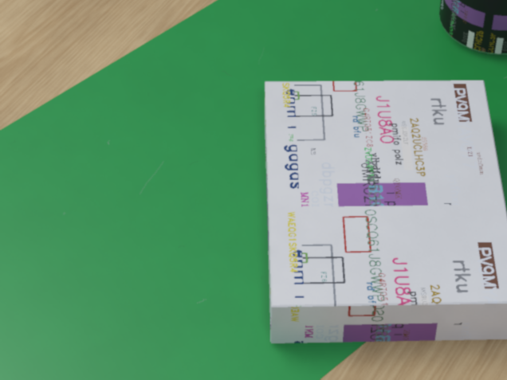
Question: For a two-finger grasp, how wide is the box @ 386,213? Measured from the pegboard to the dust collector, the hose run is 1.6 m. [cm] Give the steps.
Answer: Depth ≈ 82.4 cm
Endpoints: (267, 212), (505, 208)
Size in the image = √((505 − 267)² + (212 − 208)²) = 238 px
Focal length ≈ 1470 px
Actual size = depth × size in the image ÷ focal length = 82.4 × 238 ÷ 1470 = 13.3 cm
